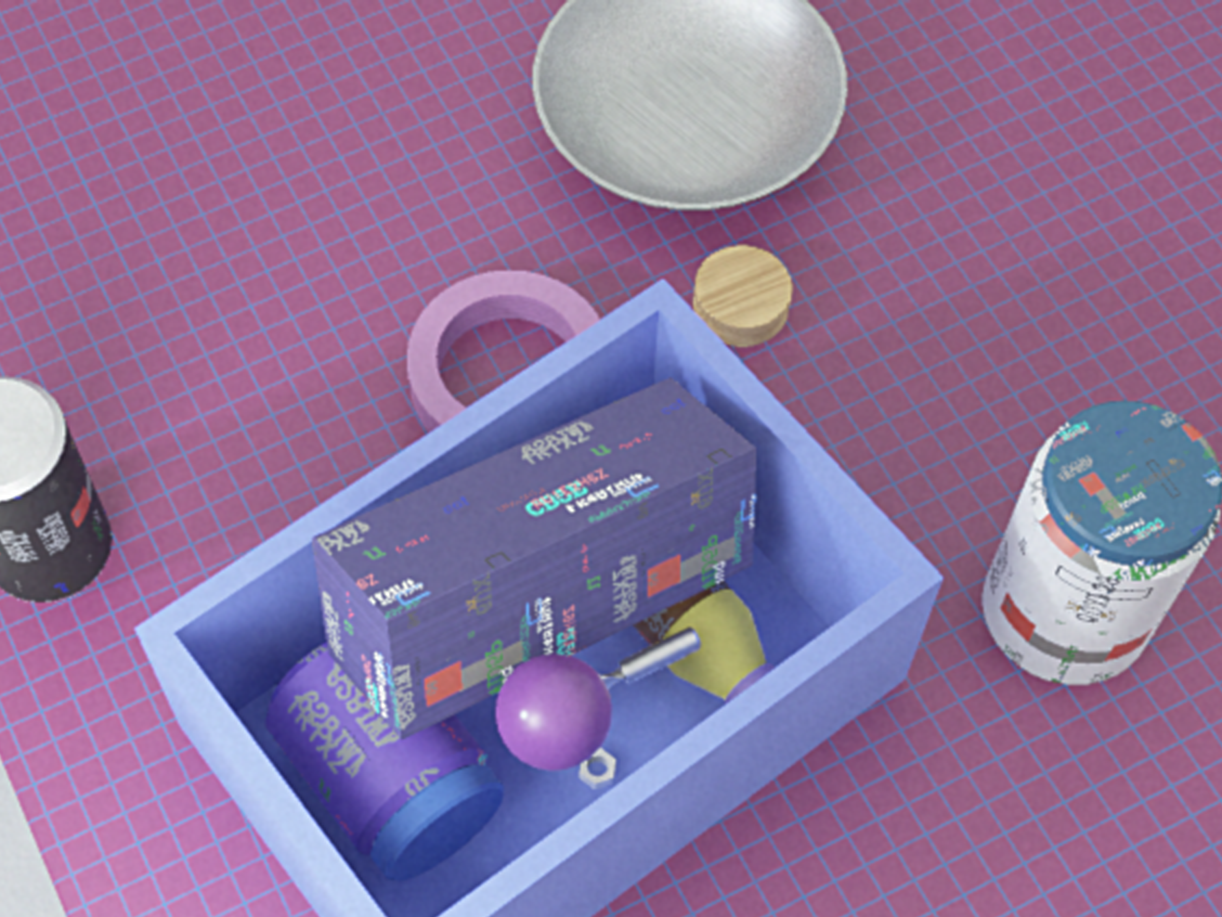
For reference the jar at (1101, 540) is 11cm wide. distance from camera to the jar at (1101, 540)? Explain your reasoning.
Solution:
Physical size = 11.0 cm, as given
Edge pixels: (1024, 494), (1180, 591)
Apparent size = √((1180 − 1024)² + (591 − 494)²) = 184 px
Focal length ≈ 2100 px
Depth = focal length × physical size ÷ apparent size = 2100 × 11.0 ÷ 184 = 125.5 cm
